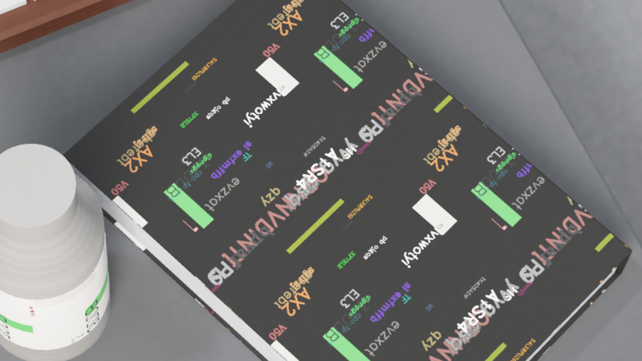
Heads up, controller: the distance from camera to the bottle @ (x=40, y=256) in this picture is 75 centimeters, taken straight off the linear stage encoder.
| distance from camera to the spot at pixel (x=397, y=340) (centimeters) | 81.5 |
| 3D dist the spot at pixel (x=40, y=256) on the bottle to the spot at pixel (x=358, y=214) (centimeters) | 13.6 |
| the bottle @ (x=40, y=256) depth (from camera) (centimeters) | 75 |
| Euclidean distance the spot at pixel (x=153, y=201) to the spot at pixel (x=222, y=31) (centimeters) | 7.5 |
